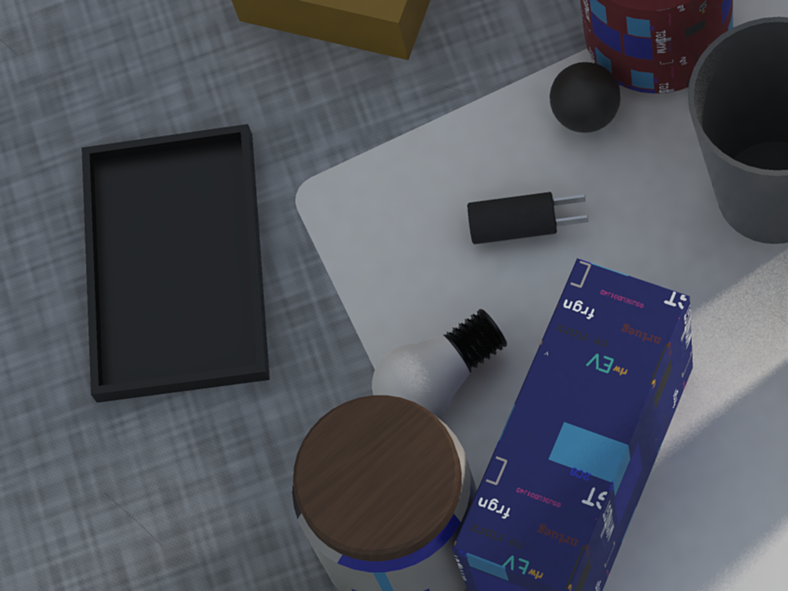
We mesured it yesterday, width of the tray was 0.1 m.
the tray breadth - 0.1 m.
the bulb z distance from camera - 1.234 m.
